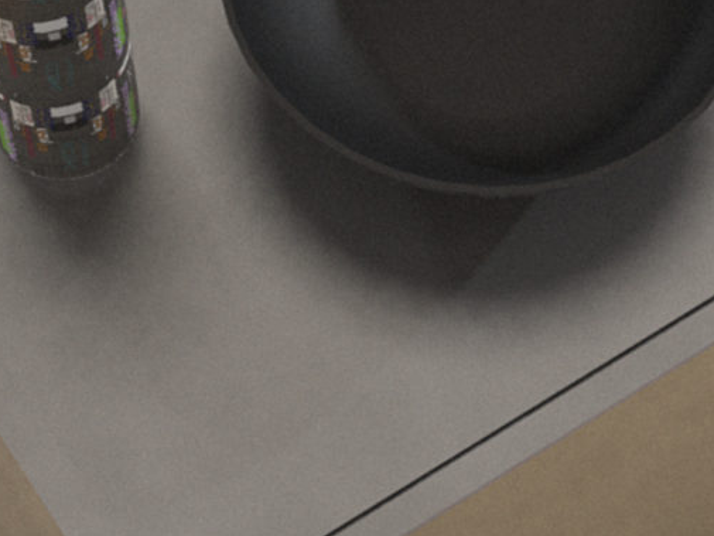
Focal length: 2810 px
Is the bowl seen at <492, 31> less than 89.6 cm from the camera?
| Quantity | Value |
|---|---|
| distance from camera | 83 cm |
yes
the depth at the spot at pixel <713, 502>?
Depth: 94.5 cm.
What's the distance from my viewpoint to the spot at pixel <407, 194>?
The depth is 81.1 cm.
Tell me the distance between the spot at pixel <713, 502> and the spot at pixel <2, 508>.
It comes to 23.8 cm.
